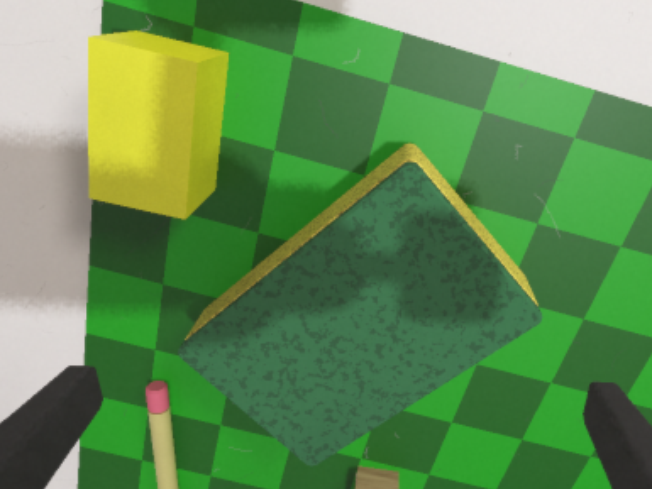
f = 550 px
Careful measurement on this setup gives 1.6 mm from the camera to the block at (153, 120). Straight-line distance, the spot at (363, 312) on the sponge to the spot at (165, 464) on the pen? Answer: roughly 138 mm
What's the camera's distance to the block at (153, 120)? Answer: About 171 mm, going by the photo. Is 1.6 mm a typo?
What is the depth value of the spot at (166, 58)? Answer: roughly 163 mm
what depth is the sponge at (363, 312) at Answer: roughly 189 mm
